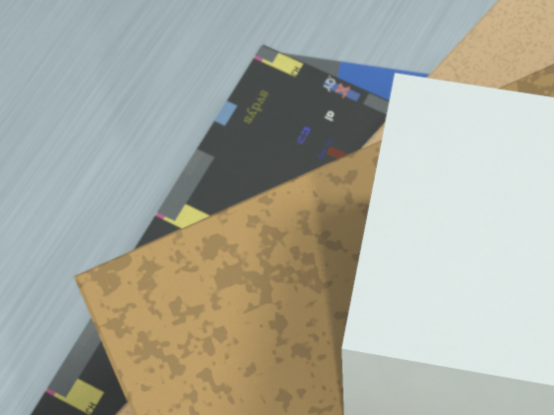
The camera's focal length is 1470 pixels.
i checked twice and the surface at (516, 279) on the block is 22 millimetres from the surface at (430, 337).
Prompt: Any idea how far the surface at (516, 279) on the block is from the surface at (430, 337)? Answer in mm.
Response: 22 millimeters

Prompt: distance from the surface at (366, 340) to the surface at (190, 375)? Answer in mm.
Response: 80 millimeters

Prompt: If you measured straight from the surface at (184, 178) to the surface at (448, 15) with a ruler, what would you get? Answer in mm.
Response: 138 millimeters

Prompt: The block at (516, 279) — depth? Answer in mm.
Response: 305 millimeters

